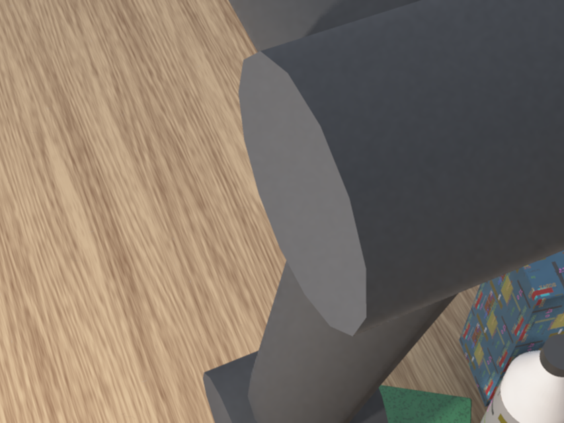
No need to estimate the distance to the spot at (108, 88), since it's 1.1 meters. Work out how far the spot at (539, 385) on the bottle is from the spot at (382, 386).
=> Straight line: 0.18 meters.
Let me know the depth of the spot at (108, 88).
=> The camera is 1.1 meters from the spot at (108, 88).
